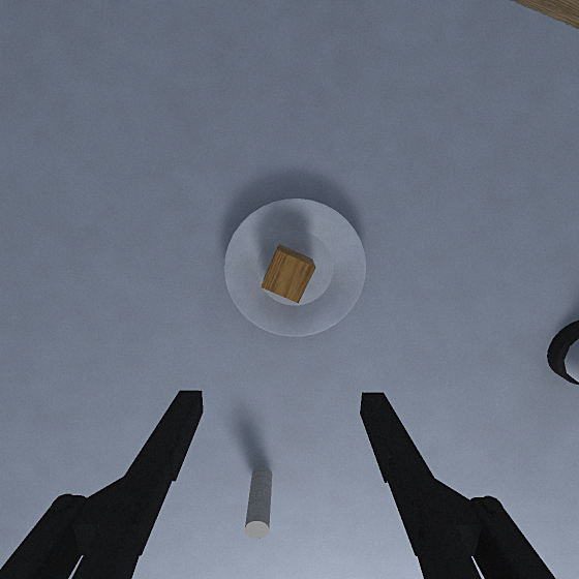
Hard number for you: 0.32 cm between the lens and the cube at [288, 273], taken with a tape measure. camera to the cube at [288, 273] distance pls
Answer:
That 0.32 cm doesn't fit this picture. I'd estimate 0.324 meters.
